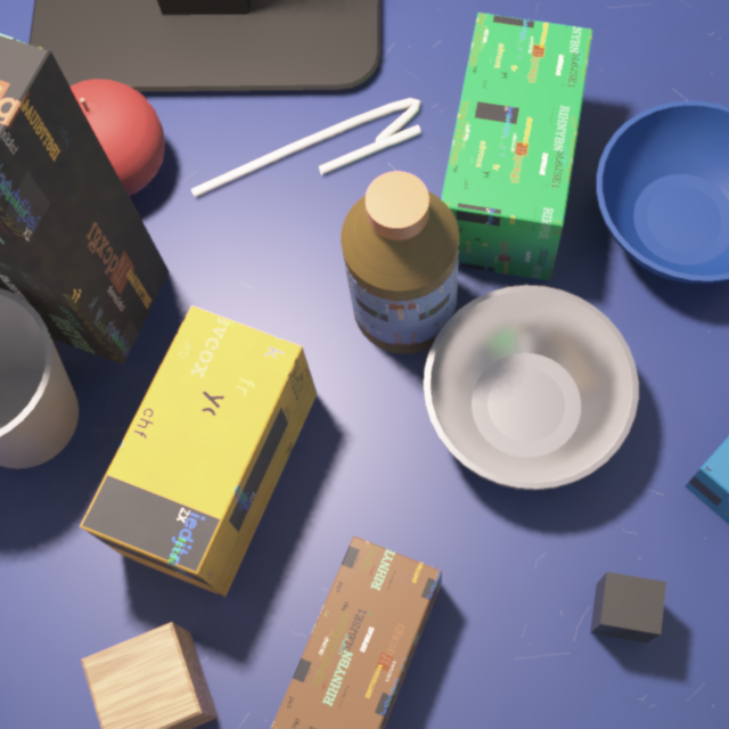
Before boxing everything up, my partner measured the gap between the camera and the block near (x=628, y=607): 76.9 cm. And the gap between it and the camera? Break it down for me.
Distance from the camera ≈ 76.9 cm (given)
Answer: 76.9 cm
